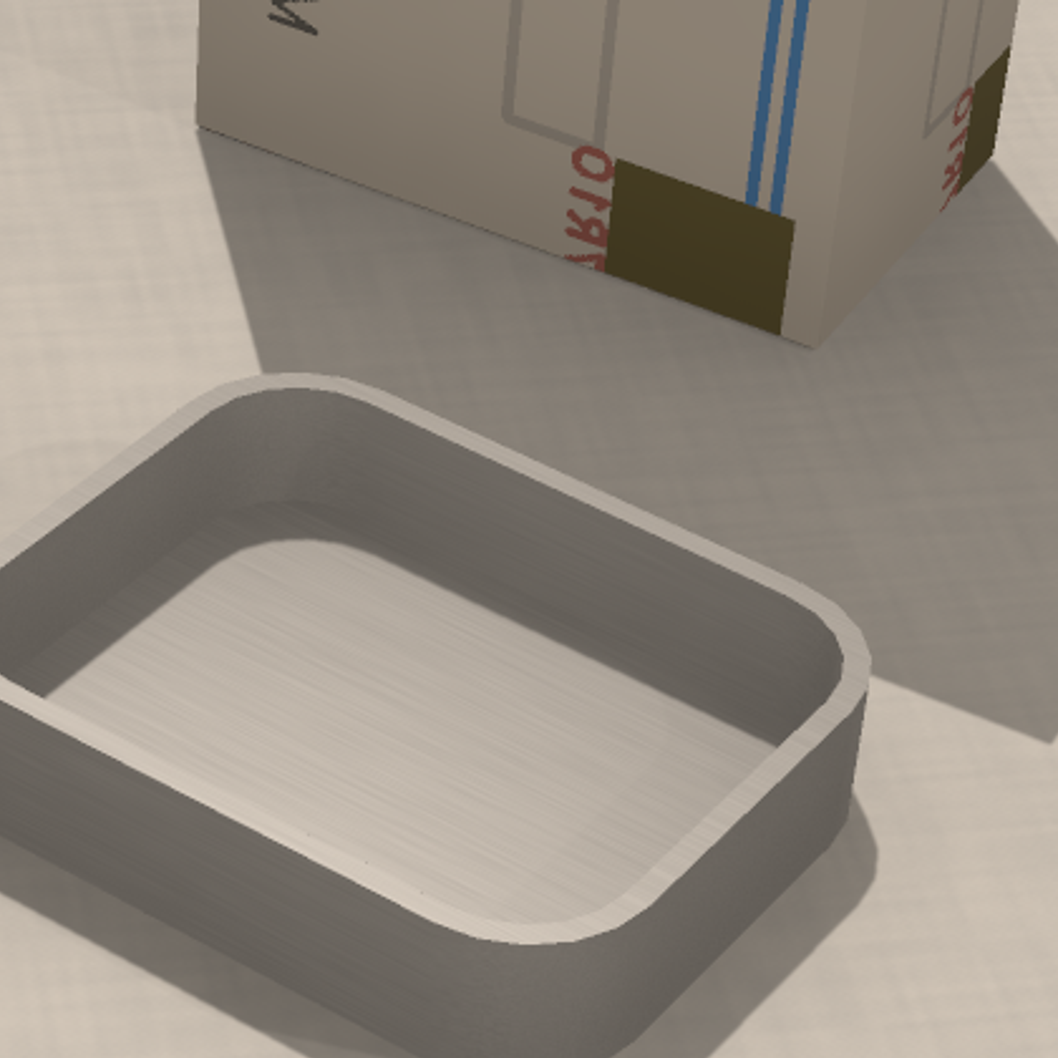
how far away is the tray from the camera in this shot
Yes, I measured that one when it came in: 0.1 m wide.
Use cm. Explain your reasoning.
Physical size ≈ 10.0 cm (from the question)
Endpoints: (22, 527), (772, 902)
Size in pixels = sqrt((772 - 22)^2 + (902 - 527)^2) = 839 px
Focal length ≈ 4590 px
Depth = focal length * physical size / size in pixels = 4590 * 10.0 / 839 = 54.7 cm
